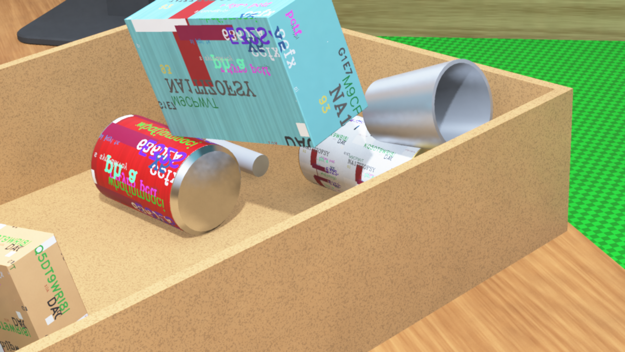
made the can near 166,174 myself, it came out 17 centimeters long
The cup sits 133.7 centimeters from the camera.
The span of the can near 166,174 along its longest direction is 17 centimeters.
